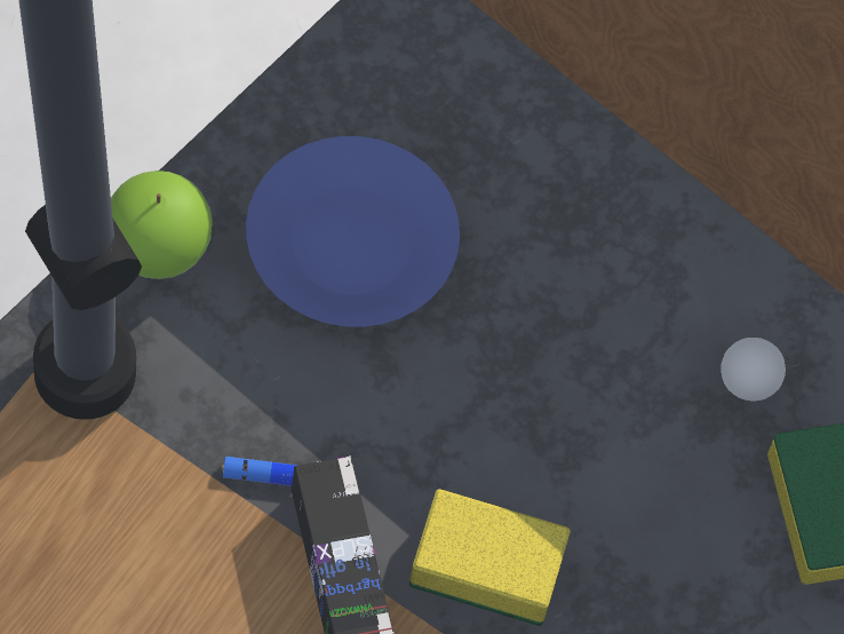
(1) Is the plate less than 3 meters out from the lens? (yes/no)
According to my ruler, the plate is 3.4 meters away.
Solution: no
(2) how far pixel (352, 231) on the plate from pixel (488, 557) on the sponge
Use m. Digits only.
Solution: 0.4
